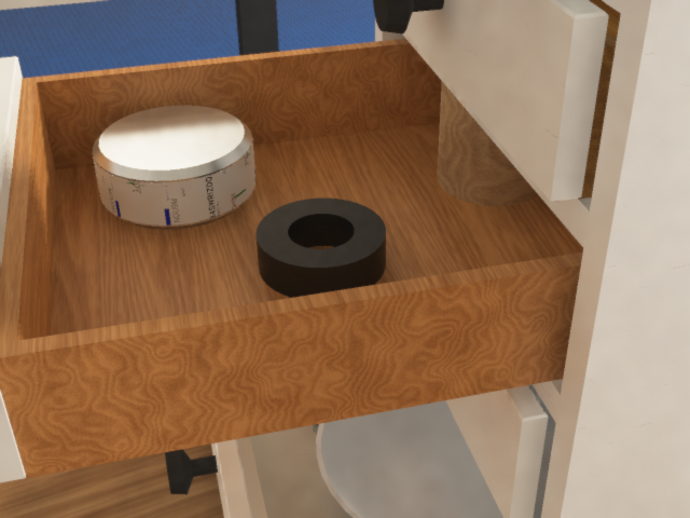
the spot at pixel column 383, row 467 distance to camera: 56.8 cm
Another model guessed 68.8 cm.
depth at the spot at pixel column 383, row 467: 56.8 cm
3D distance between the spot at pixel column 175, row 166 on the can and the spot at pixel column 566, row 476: 23.8 cm
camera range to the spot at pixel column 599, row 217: 31.8 cm
